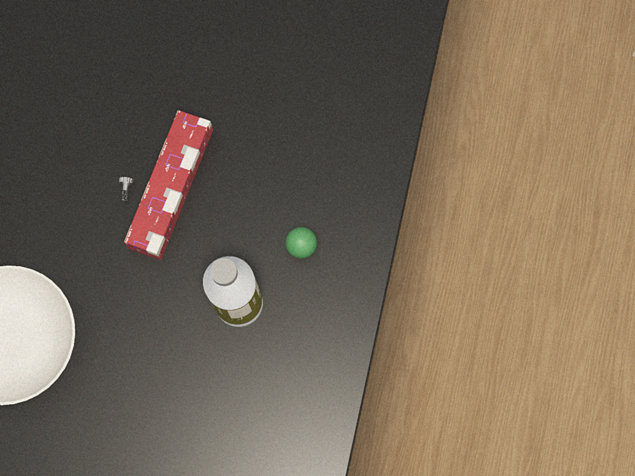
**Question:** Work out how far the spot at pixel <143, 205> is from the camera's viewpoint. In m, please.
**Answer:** 1.8 metres

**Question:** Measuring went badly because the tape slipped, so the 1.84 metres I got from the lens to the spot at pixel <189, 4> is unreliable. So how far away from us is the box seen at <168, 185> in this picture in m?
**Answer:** 1.81 metres

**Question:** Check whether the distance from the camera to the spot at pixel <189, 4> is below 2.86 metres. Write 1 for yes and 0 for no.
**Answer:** 1

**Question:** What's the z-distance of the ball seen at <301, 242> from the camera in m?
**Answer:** 1.78 metres

